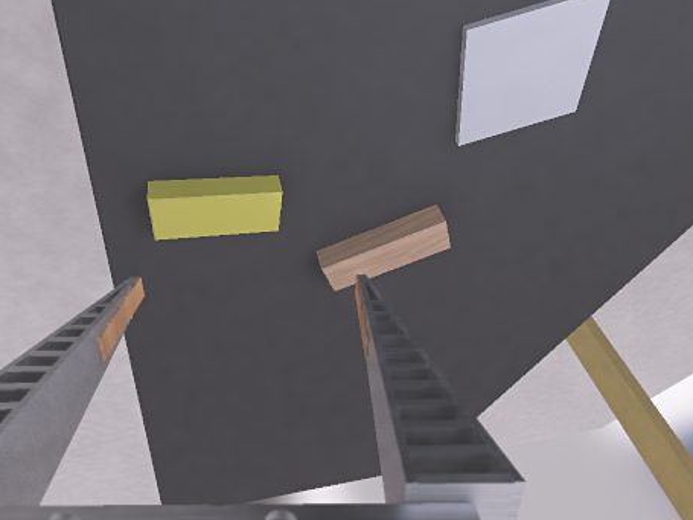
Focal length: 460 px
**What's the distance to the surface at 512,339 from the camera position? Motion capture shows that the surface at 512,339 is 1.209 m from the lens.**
1.209 m.

